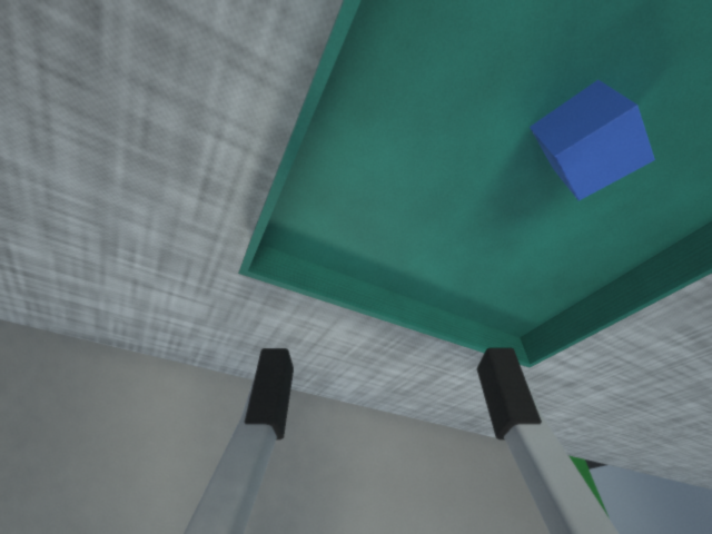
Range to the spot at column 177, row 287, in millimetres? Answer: Approx. 200 mm.
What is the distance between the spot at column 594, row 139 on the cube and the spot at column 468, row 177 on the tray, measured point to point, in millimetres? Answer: Approx. 46 mm.
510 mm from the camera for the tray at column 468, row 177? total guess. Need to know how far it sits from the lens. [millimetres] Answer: Approx. 140 mm.
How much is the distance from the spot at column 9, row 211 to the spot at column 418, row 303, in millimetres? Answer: Approx. 217 mm.
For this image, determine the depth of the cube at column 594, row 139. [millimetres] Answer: Approx. 104 mm.
